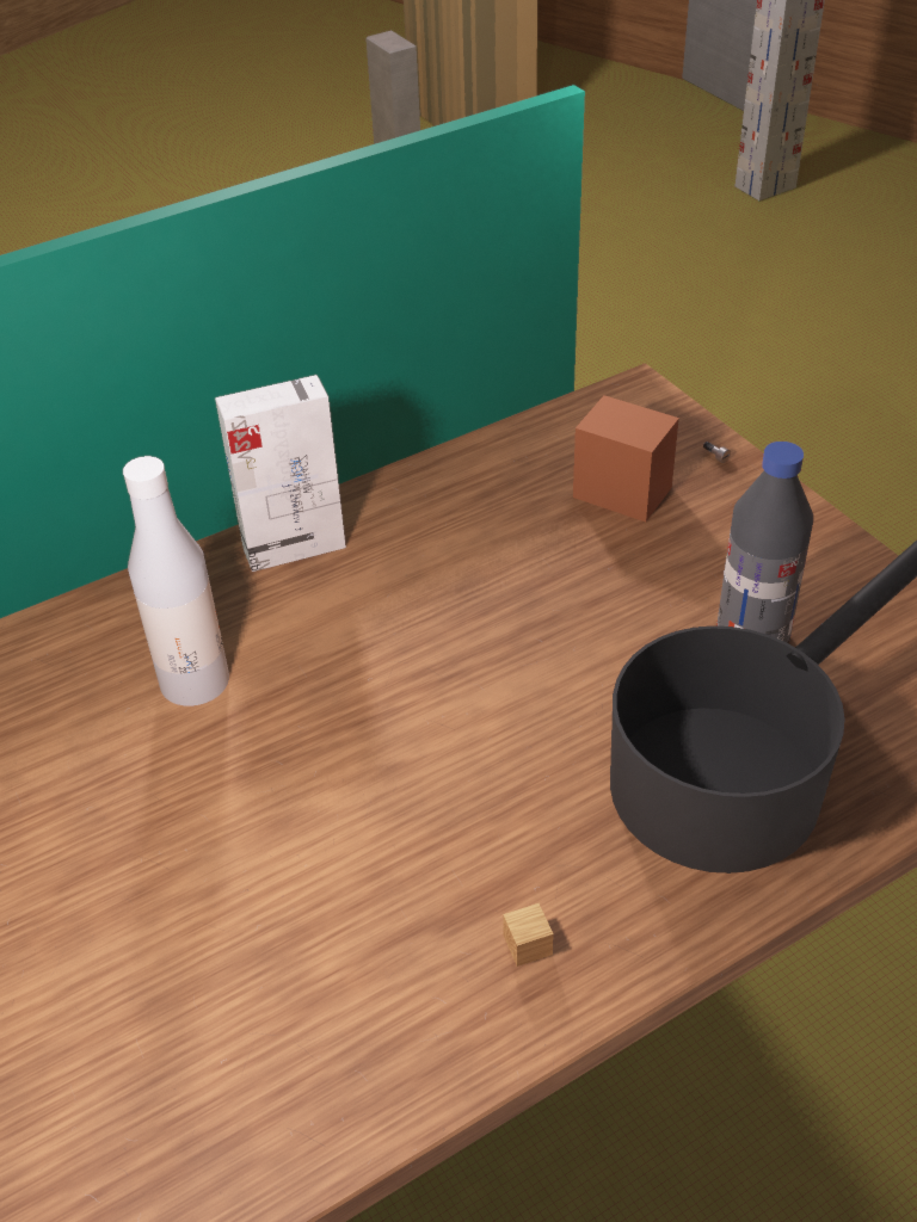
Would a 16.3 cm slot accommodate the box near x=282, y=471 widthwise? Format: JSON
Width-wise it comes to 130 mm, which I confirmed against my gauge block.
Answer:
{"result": true}
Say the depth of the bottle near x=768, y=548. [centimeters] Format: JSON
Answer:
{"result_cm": 149.9}
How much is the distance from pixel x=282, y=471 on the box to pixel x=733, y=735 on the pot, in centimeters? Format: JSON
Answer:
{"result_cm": 63.5}
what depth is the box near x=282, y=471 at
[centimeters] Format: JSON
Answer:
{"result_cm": 168.4}
